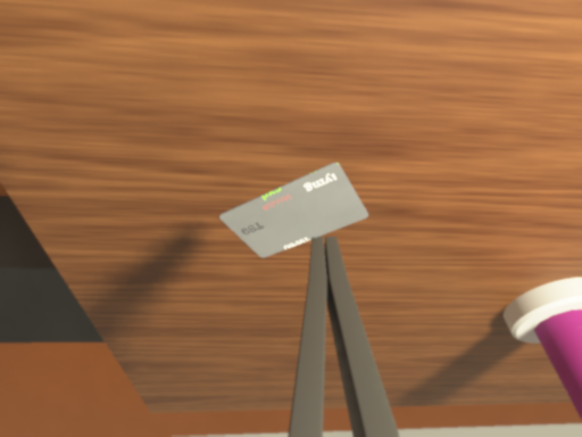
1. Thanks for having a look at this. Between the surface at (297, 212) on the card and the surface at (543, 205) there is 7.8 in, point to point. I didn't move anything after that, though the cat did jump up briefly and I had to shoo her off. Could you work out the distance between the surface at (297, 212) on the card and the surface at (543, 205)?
7.8 in.
